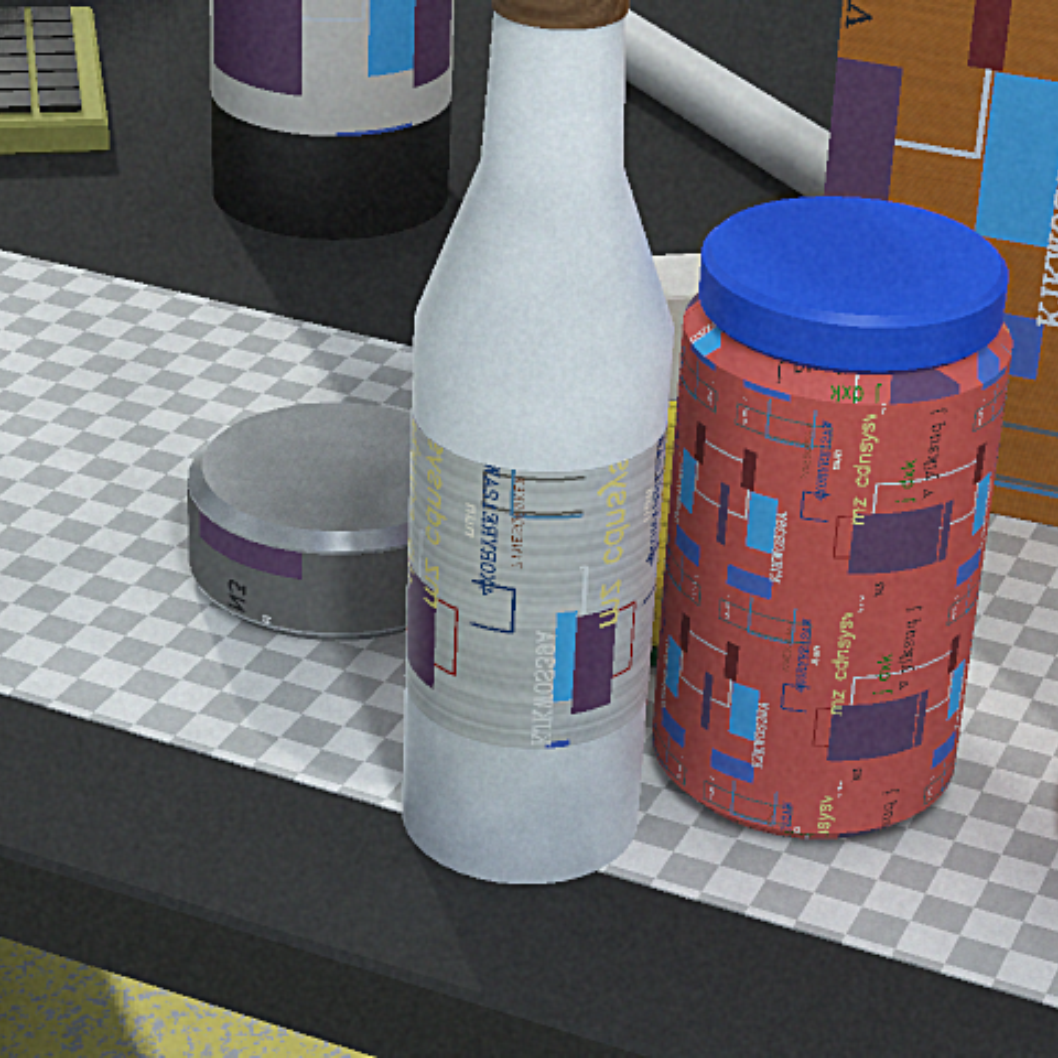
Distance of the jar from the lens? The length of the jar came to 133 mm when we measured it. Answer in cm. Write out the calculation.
Physical span ≈ 13.3 cm (as stated)
Edges: (797, 837), (861, 199)
Apparent span = sqrt((861 - 797)^2 + (837 - 199)^2) = 641 px
Focal length ≈ 2900 px
Depth = focal length * physical span / apparent span = 2900 * 13.3 / 641 = 60.2 cm
